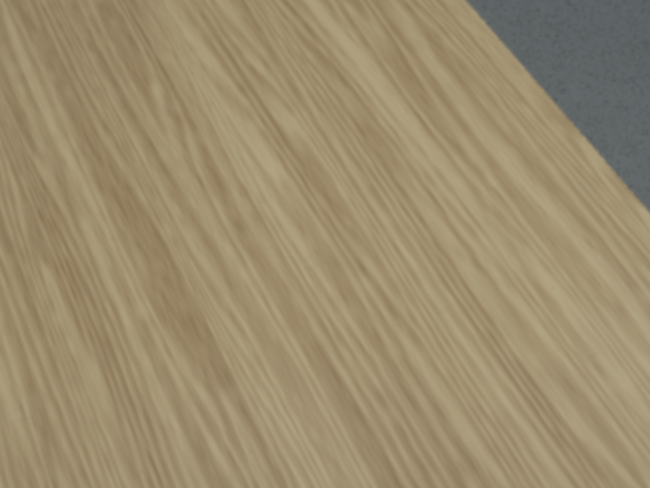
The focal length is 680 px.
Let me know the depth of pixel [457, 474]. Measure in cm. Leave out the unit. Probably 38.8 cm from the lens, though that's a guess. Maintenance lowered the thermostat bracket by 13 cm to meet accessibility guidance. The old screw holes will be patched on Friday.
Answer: 30.9
